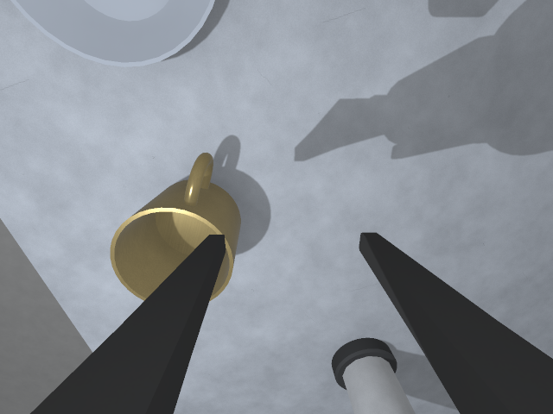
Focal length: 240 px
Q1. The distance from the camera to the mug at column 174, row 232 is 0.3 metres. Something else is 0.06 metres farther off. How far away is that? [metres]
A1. 0.36 metres.

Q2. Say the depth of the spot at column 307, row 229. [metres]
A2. About 0.316 metres.

